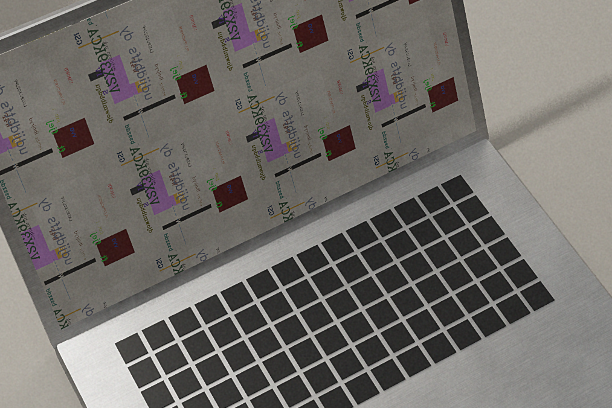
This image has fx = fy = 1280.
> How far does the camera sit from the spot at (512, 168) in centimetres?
Maybe 89 centimetres.
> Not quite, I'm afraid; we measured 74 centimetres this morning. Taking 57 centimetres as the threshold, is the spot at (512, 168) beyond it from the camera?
Yes.
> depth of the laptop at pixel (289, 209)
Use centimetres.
That's 71 centimetres.
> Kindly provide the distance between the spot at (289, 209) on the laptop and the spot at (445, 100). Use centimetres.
I get 11 centimetres.
